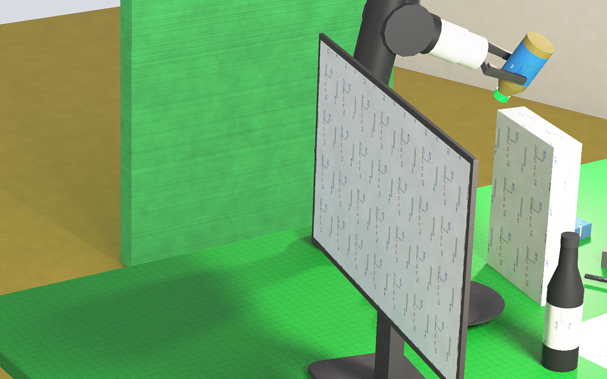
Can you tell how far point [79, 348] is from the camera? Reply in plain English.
3.4m from the camera.
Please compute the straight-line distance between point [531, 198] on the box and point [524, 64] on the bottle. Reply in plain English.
I'd say 0.32m.
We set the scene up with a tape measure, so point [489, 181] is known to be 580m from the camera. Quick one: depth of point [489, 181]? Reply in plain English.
580m can't be right. It looks like about 6.65m.
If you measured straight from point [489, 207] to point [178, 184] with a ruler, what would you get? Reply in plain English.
I get 2.01m.
